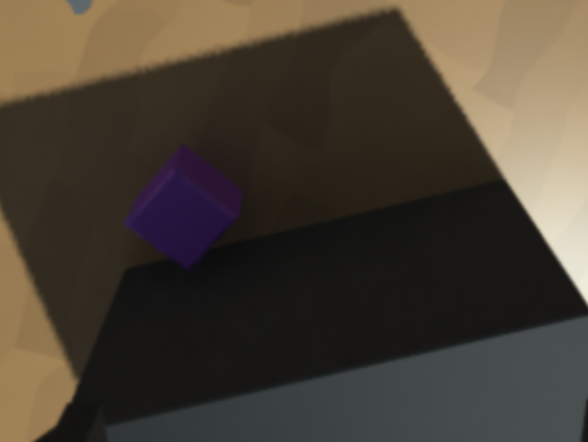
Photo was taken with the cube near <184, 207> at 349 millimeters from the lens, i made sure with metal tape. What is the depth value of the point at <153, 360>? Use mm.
312 millimeters.
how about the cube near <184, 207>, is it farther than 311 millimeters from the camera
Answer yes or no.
Yes.
